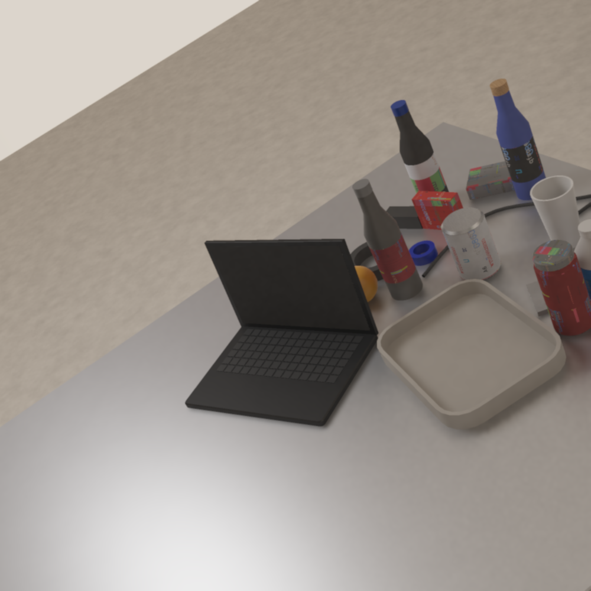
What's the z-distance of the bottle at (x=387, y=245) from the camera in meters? 1.58
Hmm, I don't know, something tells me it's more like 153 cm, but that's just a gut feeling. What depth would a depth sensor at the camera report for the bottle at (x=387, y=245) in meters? 1.58
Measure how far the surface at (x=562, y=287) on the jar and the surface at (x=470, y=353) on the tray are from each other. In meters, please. 0.19
